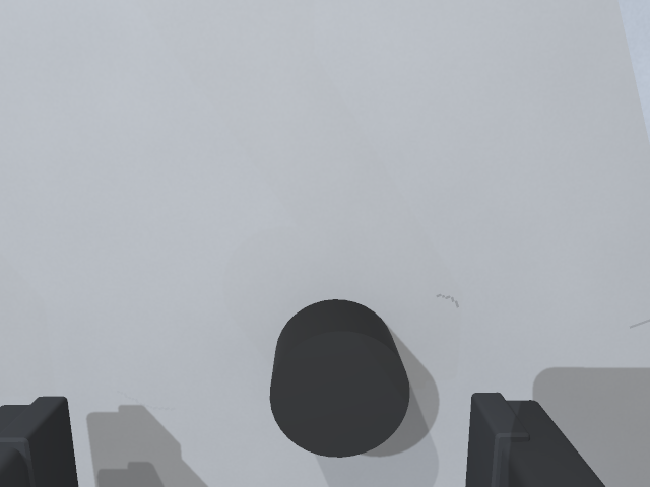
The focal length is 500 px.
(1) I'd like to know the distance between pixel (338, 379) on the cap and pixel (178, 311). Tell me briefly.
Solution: Looks like 4.1cm.
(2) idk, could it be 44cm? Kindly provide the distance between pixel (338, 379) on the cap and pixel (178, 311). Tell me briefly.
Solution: About 4.1cm apart.
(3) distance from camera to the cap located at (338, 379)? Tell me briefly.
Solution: About 10.1cm from the camera.
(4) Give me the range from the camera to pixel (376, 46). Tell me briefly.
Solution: Roughly 10.4cm.
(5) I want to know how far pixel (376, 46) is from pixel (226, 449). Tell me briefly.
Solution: Around 10cm, point to point.
